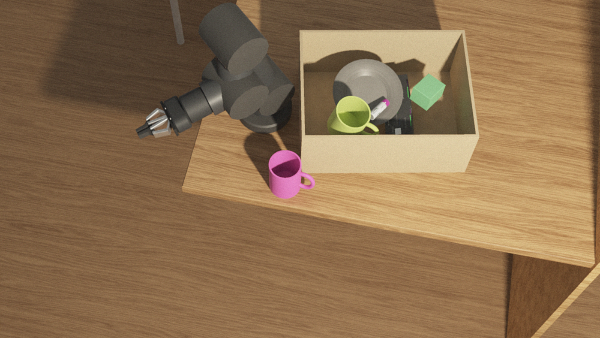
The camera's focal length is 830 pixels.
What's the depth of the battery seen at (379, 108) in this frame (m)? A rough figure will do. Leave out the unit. 2
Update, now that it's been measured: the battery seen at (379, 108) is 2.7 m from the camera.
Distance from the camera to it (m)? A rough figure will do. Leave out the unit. 2.7
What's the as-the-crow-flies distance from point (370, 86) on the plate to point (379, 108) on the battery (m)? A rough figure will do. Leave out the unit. 0.1
